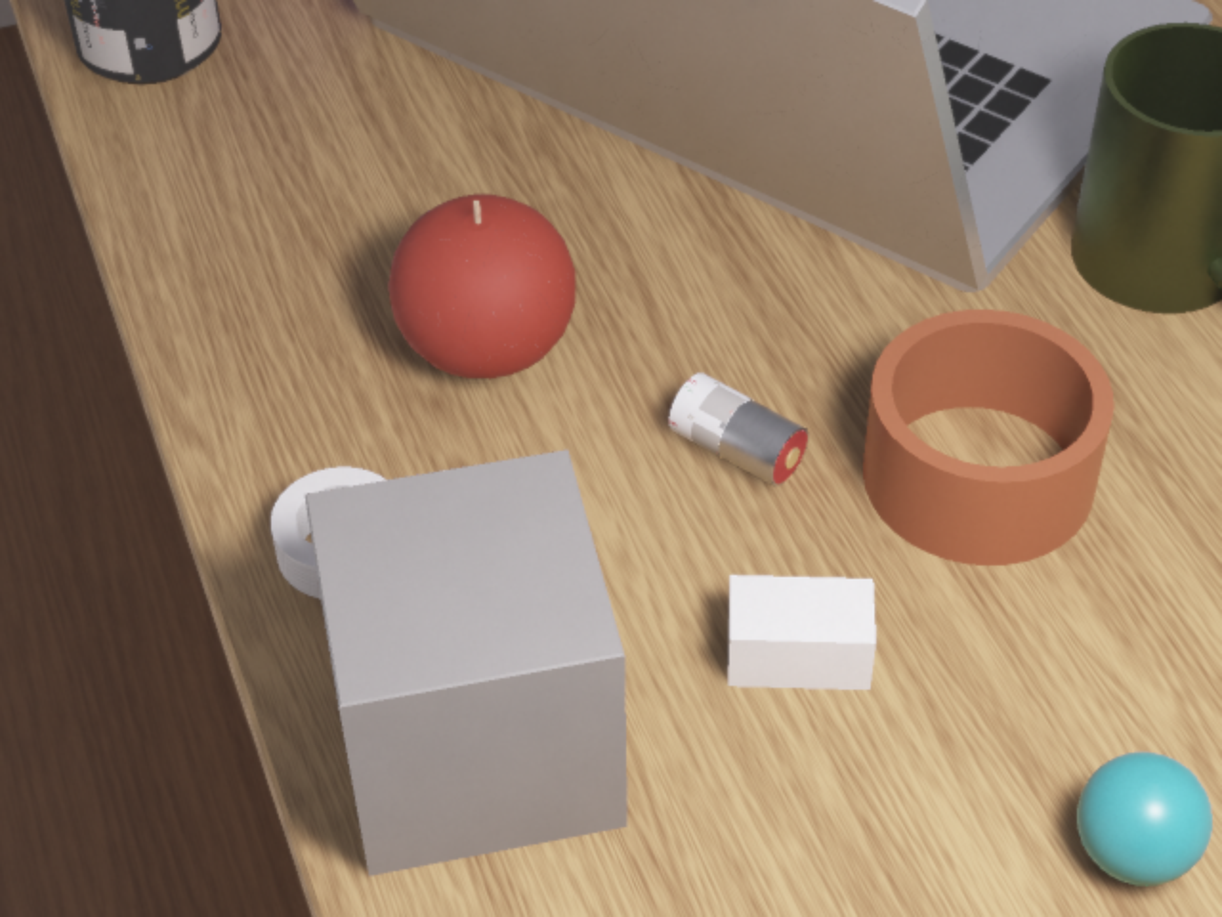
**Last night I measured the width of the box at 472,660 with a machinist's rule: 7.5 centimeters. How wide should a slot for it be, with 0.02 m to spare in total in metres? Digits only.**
0.095

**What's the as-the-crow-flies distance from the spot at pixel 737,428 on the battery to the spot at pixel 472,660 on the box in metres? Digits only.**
0.173

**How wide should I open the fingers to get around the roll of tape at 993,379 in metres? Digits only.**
0.073

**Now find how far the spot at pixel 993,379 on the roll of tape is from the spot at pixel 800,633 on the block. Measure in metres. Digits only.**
0.135

